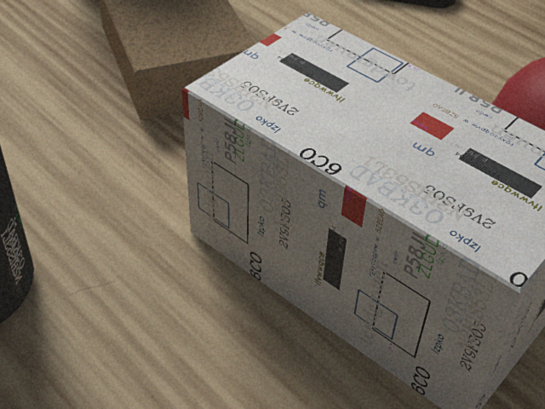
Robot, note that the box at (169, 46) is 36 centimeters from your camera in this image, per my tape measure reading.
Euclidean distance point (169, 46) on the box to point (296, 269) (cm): 13.4
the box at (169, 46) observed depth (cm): 36
